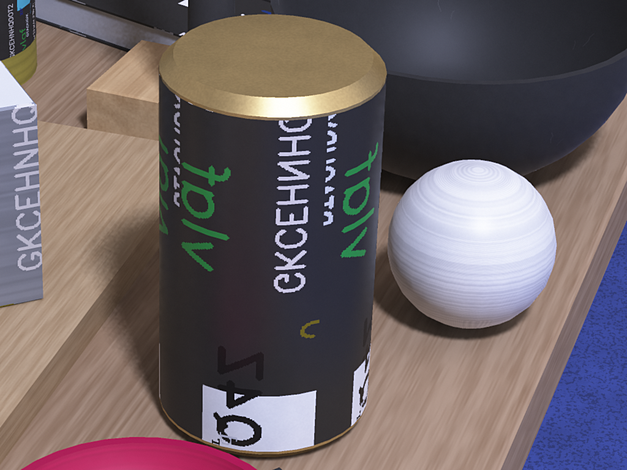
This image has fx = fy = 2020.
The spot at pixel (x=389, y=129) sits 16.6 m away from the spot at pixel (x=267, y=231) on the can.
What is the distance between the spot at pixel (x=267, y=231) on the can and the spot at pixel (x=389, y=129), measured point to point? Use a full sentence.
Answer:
Roughly 16.6 centimetres. The 16.6 m figure must have the wrong number or unit.
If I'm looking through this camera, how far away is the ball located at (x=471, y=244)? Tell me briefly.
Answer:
Depth: 65.4 centimetres.
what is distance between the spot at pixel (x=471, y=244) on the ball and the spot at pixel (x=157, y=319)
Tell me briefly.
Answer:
About 11.2 centimetres apart.
